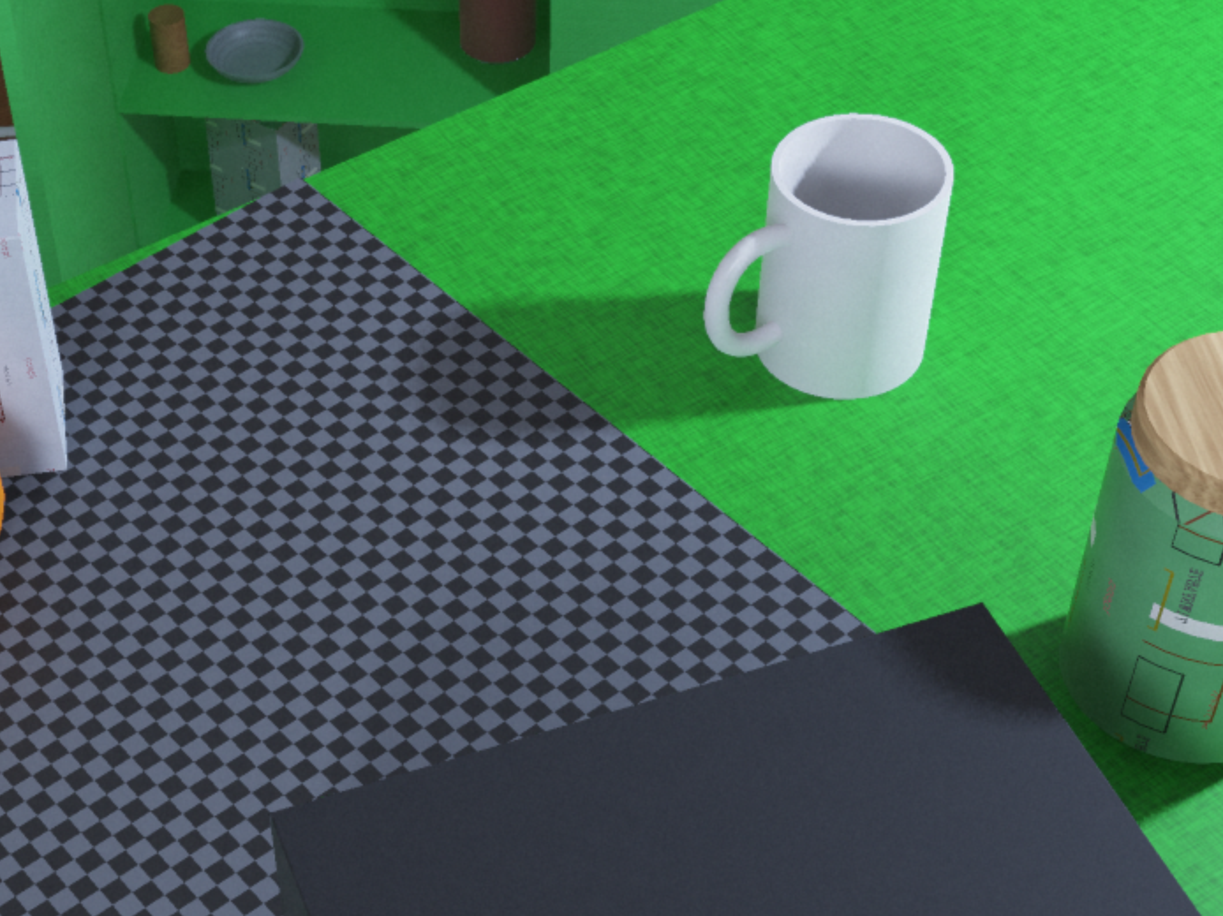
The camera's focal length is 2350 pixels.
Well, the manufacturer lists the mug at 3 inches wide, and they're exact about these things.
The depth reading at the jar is 29 inches.
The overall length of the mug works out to 4 inches.
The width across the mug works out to 3 inches.
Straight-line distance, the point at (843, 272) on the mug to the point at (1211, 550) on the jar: 8 inches.
